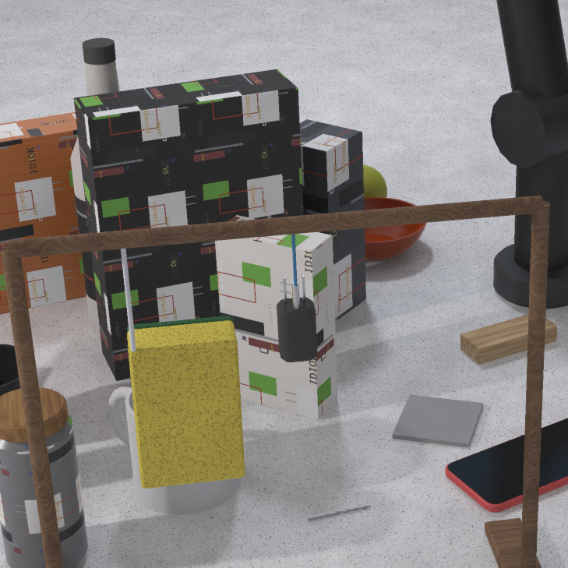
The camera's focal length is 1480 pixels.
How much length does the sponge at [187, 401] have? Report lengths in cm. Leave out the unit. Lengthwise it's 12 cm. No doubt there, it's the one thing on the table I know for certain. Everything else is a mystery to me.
12
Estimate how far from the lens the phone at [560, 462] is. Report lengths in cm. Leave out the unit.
132
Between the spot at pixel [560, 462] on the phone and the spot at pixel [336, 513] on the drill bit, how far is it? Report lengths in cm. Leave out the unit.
21
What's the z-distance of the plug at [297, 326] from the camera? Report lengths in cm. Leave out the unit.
102
